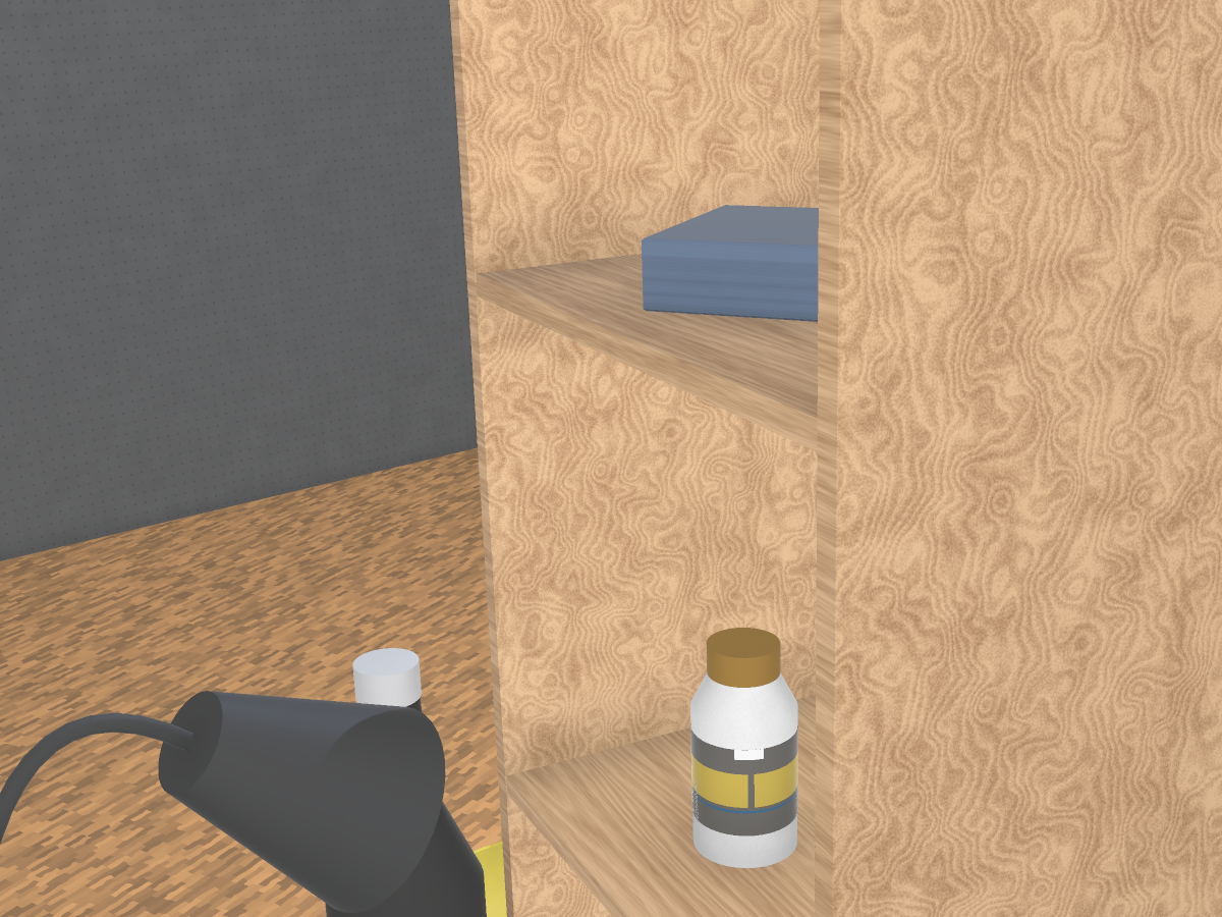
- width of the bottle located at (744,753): 4.3 cm
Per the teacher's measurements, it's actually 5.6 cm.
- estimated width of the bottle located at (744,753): 5.6 cm
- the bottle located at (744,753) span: 12.8 cm
